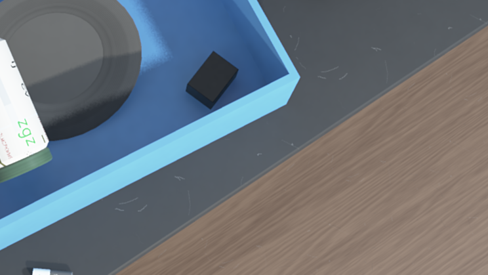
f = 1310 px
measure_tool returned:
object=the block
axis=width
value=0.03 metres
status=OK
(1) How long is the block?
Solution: 0.04 metres.
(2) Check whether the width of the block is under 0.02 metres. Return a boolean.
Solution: False
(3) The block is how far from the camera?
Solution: 1.15 metres.
